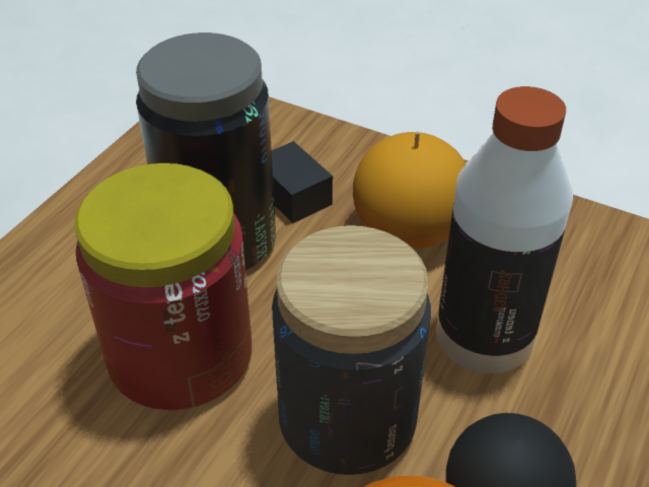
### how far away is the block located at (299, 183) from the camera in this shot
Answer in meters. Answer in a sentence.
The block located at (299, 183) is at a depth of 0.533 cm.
Roughly 0.533 metres. The 0.533 cm figure must have the wrong number or unit.

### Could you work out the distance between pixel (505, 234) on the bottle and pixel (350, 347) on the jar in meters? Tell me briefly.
~0.095 metres

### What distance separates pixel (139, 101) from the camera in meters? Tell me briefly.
Estimated at 0.448 metres.

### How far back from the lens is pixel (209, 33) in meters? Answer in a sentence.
The depth is 0.461 metres.

